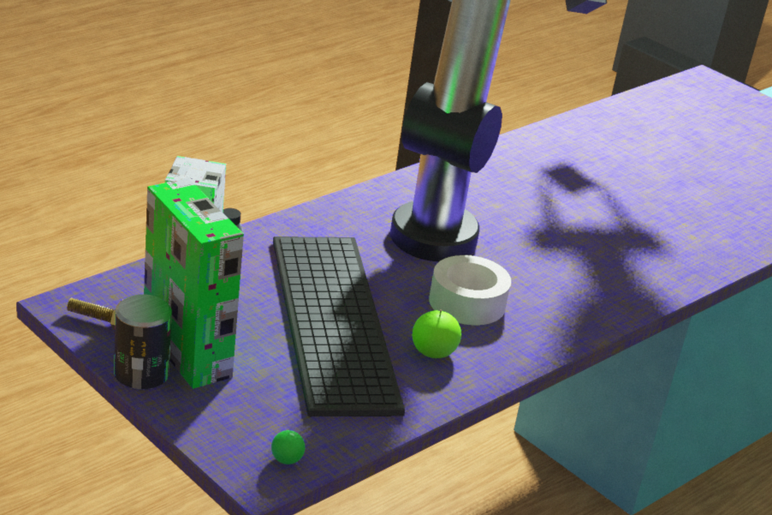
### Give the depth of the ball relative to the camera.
1.79 m.

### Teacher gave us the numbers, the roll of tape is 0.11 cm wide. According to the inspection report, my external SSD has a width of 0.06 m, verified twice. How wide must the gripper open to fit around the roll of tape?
That 0.11 cm doesn't fit this picture. I'd estimate 0.11 m.

